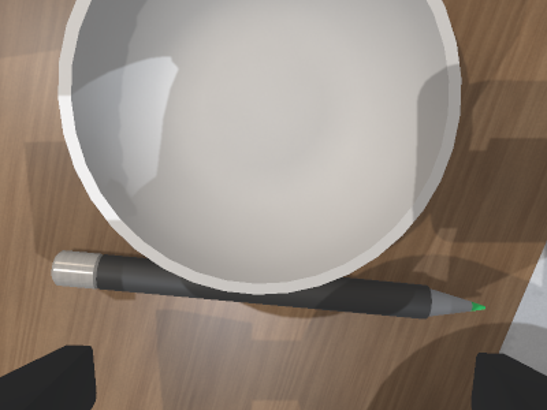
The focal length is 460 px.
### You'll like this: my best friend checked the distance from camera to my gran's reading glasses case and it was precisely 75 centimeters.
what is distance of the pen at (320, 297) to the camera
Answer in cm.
14.2 centimeters

